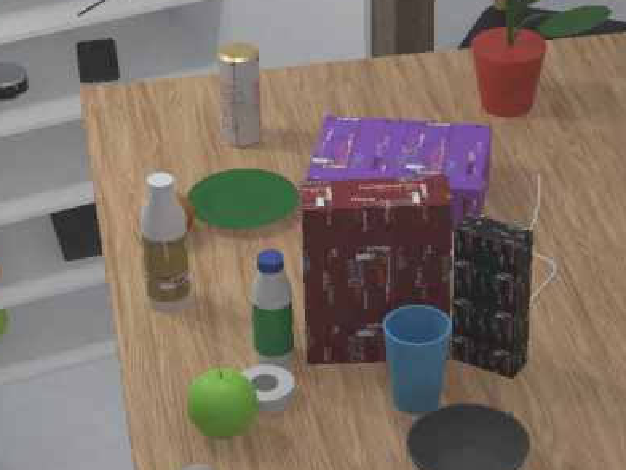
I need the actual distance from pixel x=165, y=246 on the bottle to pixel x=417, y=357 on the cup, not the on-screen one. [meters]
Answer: 0.35
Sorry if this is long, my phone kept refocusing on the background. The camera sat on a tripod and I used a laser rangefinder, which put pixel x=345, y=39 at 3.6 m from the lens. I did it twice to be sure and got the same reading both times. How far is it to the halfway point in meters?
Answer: 1.8
